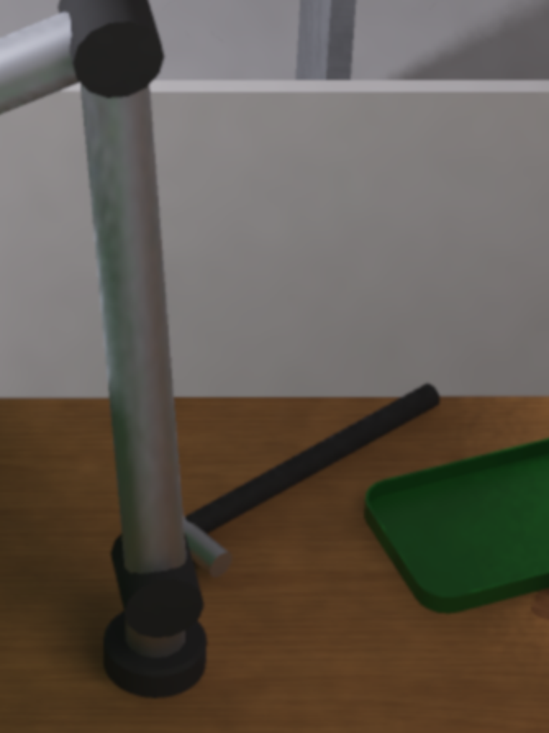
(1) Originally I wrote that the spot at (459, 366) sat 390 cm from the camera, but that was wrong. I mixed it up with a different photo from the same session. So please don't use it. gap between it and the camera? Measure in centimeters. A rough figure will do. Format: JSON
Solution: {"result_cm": 377}
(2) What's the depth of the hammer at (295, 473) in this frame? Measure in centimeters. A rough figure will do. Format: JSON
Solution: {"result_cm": 325}
